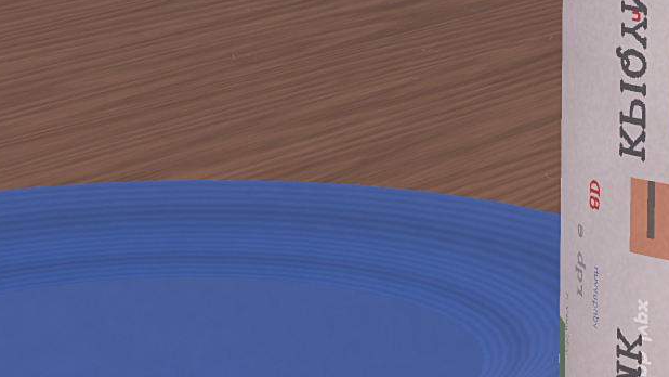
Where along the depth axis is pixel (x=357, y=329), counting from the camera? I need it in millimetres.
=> 494
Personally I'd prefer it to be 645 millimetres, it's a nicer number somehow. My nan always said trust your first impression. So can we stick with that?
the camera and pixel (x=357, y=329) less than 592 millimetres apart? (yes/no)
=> yes
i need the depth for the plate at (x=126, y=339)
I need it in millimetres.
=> 490
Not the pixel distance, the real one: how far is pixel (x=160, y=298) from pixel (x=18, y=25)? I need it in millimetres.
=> 394
